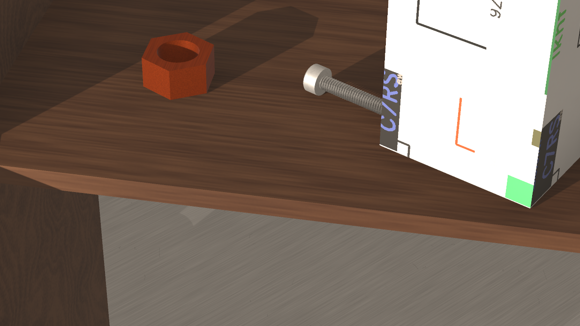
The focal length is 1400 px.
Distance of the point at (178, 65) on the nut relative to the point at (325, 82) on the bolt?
2.3 inches
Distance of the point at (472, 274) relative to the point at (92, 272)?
10.6 inches
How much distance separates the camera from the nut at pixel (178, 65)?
21.3 inches
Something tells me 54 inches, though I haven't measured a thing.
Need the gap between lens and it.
21.3 inches
